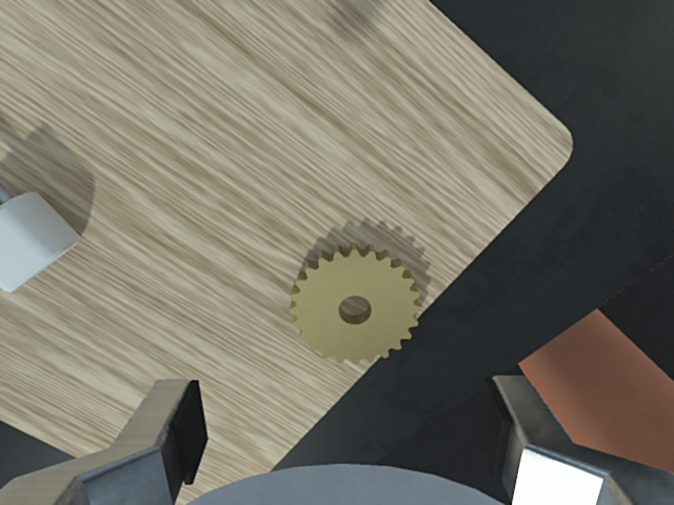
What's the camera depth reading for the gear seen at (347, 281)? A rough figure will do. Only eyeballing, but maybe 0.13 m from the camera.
Estimated at 0.18 m.
